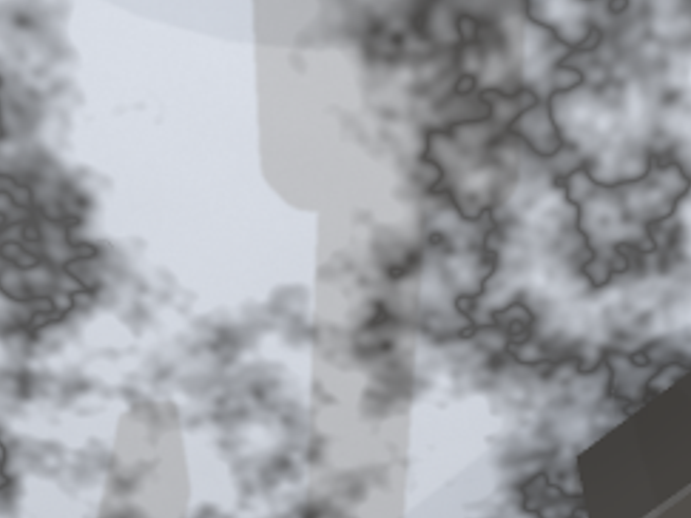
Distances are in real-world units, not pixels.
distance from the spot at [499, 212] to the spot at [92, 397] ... 3 in
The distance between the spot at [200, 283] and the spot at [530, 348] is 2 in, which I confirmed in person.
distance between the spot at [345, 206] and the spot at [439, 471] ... 2 in
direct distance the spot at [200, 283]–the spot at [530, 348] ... 2 in
